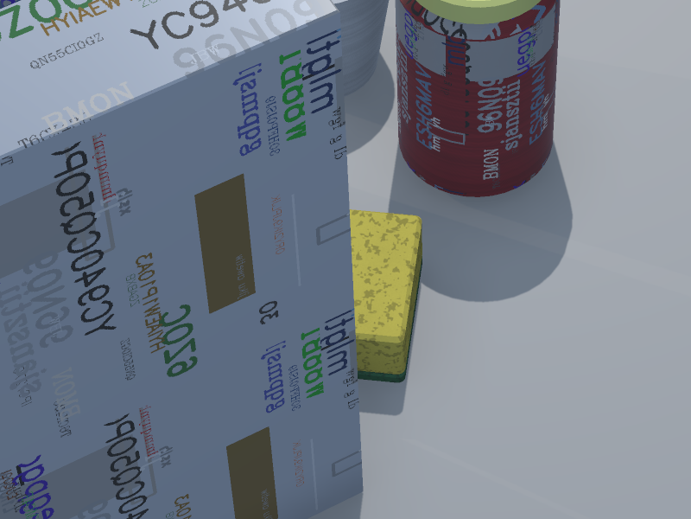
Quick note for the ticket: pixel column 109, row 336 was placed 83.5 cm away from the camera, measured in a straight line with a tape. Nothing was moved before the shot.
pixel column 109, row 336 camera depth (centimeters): 83.5
